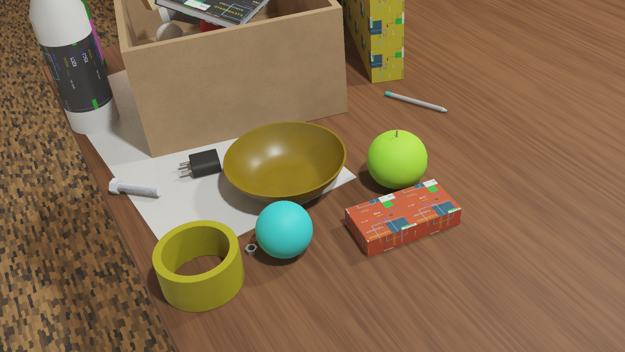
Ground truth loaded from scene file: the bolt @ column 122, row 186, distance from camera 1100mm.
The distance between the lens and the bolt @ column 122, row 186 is 1100mm.
